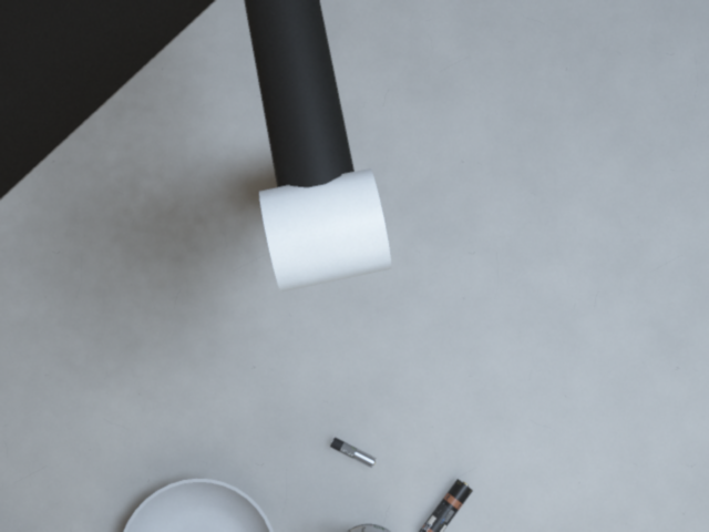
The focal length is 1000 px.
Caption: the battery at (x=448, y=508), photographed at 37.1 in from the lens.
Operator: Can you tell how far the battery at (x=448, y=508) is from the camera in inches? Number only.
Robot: 37.1
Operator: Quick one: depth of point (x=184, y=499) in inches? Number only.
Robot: 37.2
